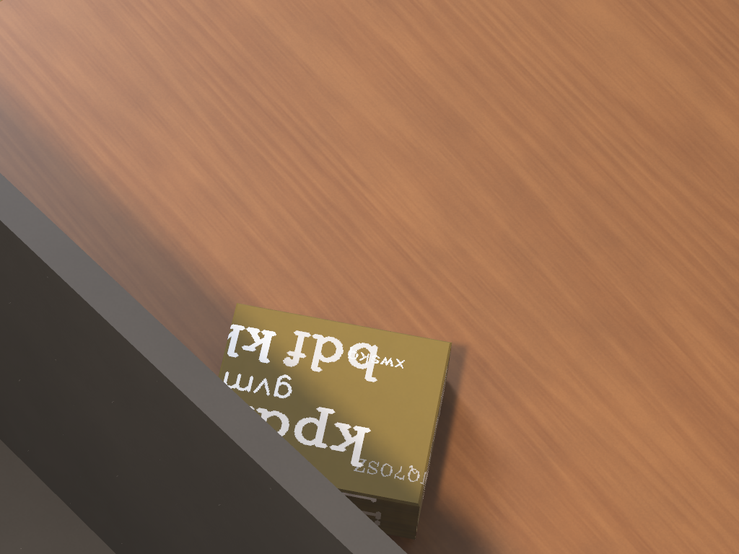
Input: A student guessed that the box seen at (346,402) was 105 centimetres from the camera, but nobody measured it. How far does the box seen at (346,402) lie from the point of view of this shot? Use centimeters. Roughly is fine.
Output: 98 centimetres from the camera.
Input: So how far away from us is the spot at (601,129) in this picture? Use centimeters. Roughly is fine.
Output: Somewhere near 108 centimetres.
